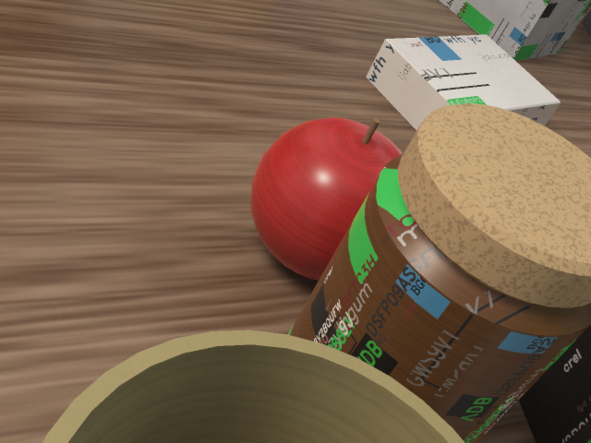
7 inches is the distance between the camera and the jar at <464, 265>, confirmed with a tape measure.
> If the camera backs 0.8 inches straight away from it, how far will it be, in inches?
It works out to 7.8 inches.
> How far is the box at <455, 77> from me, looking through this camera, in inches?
The depth is 16.9 inches.
